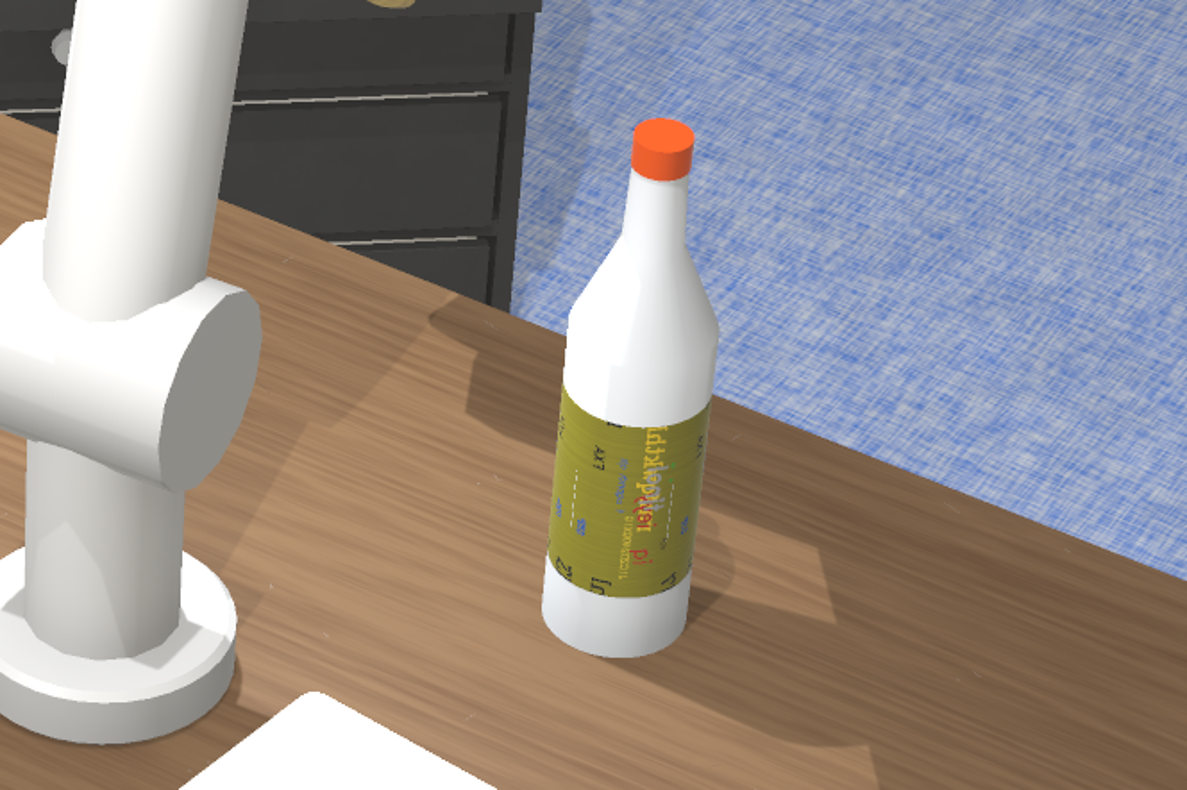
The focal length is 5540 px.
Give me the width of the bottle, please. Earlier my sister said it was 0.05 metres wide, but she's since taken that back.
roughly 0.07 metres

